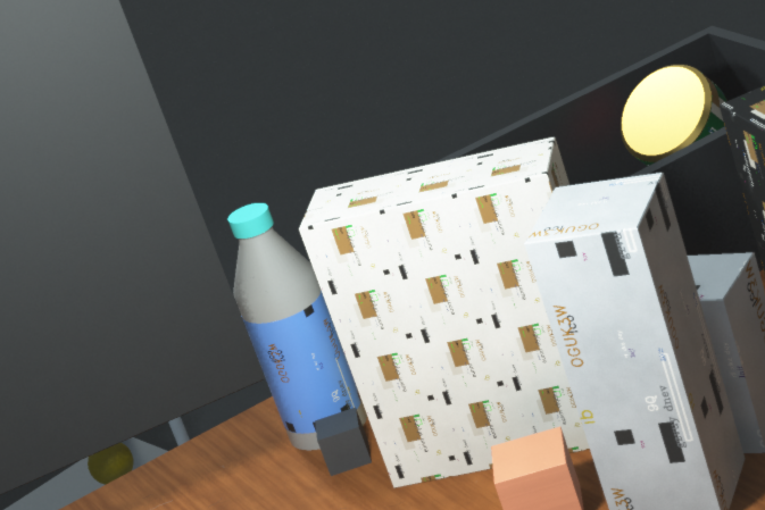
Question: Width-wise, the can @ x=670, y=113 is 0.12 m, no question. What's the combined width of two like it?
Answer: 0.24 m

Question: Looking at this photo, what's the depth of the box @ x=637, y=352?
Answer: 1.84 m

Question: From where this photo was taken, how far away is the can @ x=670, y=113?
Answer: 2.34 m

